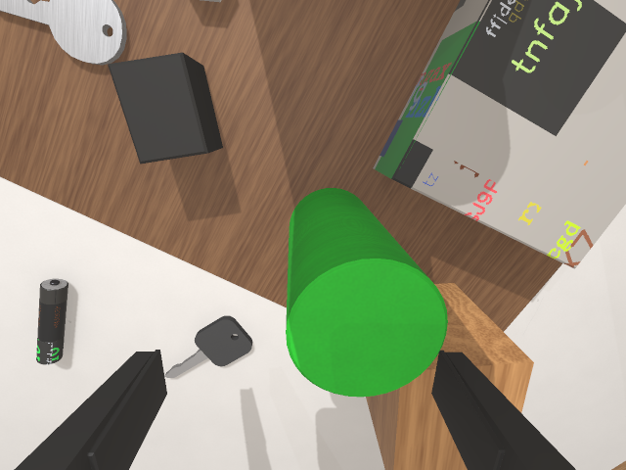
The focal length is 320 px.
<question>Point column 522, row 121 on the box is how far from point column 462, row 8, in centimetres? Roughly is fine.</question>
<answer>approx. 5 centimetres</answer>
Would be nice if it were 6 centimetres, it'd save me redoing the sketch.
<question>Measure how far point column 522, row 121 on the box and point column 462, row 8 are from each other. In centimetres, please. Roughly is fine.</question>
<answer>approx. 5 centimetres</answer>
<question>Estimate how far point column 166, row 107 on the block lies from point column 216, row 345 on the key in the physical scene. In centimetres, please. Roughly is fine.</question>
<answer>approx. 12 centimetres</answer>
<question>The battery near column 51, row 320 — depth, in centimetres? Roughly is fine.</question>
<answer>approx. 15 centimetres</answer>
